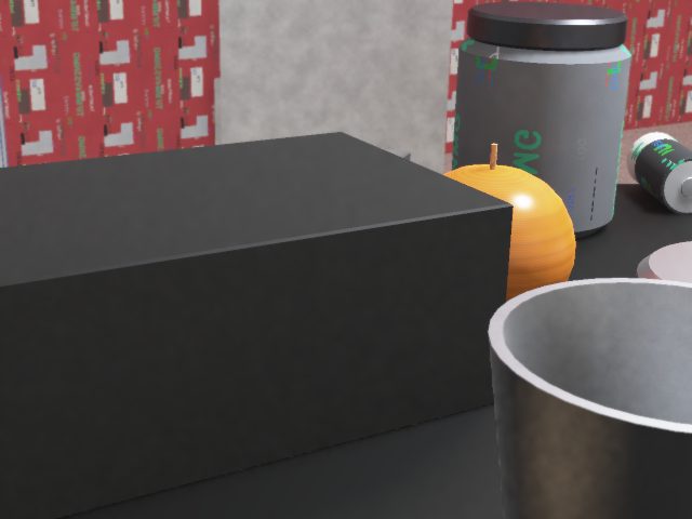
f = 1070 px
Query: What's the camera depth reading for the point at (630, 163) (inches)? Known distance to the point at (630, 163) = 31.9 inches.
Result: 31.9 inches
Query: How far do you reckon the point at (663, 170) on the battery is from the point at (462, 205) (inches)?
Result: 14 inches
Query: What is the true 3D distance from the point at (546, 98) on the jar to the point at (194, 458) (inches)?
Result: 13.9 inches
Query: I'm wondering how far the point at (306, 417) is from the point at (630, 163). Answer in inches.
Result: 18.4 inches
